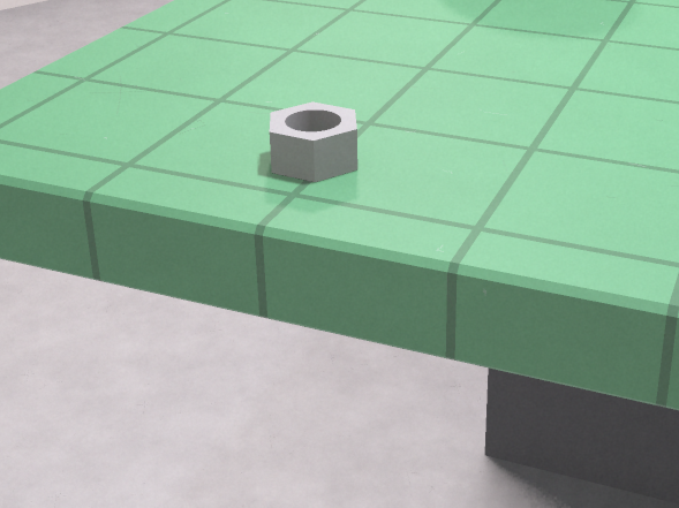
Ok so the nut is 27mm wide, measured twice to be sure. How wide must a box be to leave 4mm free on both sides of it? That comes to 35mm.
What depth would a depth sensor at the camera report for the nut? 341mm.
